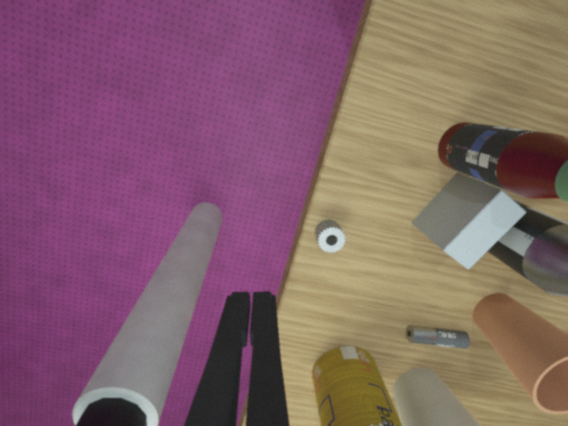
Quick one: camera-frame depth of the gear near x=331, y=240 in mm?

Its depth is about 305 millimeters.

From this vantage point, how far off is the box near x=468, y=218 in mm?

Looks like 257 millimeters.

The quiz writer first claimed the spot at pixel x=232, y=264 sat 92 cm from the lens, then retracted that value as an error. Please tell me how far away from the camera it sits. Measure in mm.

999 millimeters or so.

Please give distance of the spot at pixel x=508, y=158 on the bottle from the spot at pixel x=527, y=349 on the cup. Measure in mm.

About 182 millimeters apart.

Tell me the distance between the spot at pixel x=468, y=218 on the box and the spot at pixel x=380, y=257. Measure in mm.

Around 95 millimeters, point to point.

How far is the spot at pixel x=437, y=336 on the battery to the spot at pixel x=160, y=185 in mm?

I'd say 781 millimeters.

